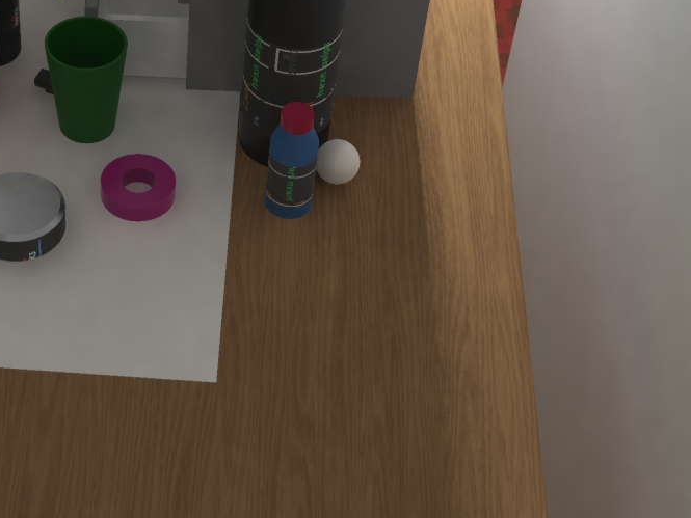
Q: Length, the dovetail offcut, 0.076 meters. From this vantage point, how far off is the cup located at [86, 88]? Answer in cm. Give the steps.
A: True size ≈ 12.0 cm
Endpoints: (86, 17), (86, 142)
Size in pixels = 142 − 17 = 125 px
Focal length ≈ 1650 px
Distance from the camera = focal length × true size / size in pixels = 1650 × 12.0 / 125 = 158.4 cm
